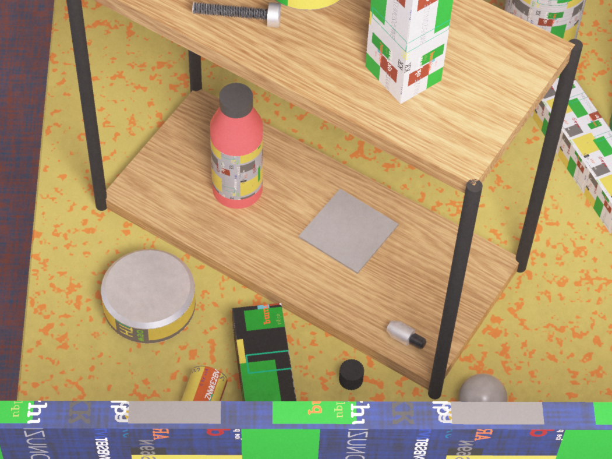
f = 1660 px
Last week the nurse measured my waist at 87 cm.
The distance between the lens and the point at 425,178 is 162.1 cm.
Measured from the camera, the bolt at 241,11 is 129 cm away.
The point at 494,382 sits 145.2 cm from the camera.
